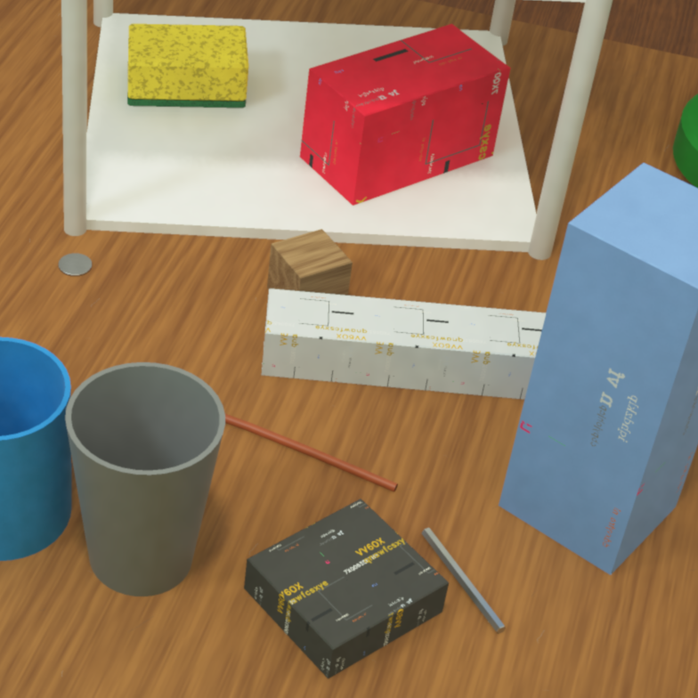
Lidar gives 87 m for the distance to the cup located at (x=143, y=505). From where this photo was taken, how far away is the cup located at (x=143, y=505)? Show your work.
87 m can't be right, so I'll go by the picture.
Physical span ≈ 7.4 cm
Edges: (78, 489), (214, 467)
Span in the image = √((214 - 78)² + (489 - 467)²) = 138 px
Focal length ≈ 1660 px
Depth = focal length × physical span / span in the image = 1660 × 7.4 / 138 = 89.0 cm
